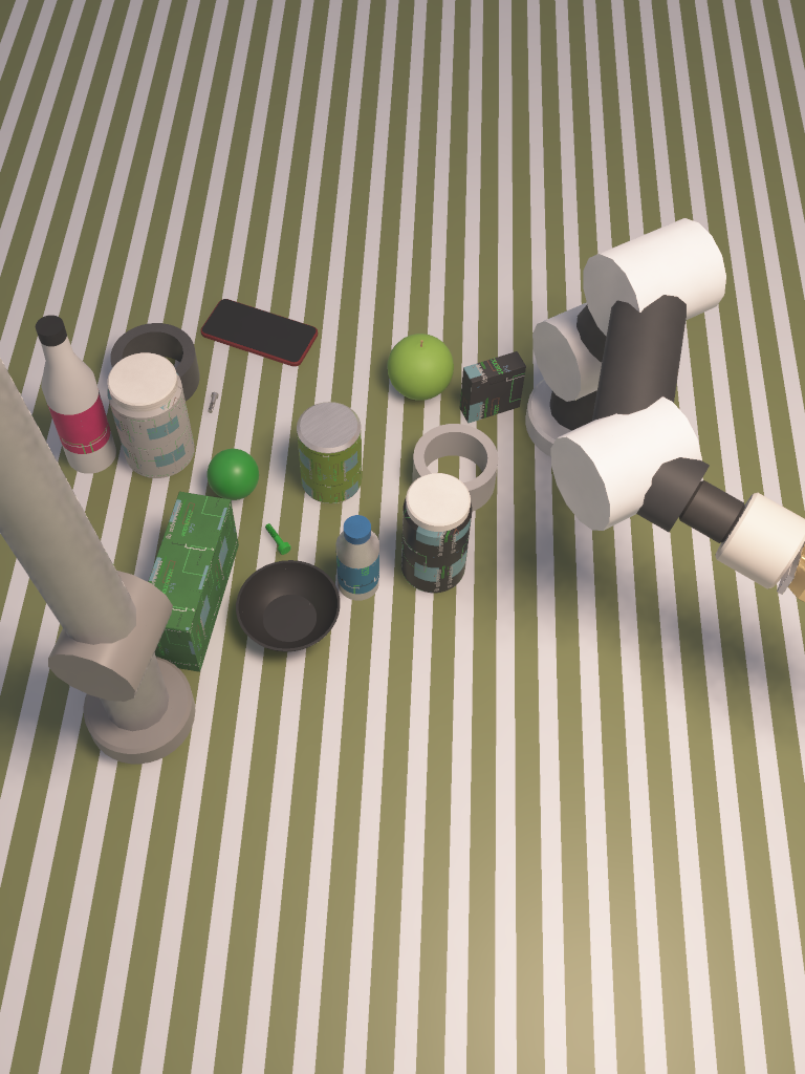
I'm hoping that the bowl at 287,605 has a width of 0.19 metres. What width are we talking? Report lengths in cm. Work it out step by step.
Depth ≈ 135.6 cm
Opposite edges: (253, 640), (323, 570)
Apparent size = √((323 - 253)² + (640 - 570)²) = 99 px
Focal length ≈ 1210 px
Actual size = depth × apparent size / focal length = 135.6 × 99 / 1210 = 11.1 cm
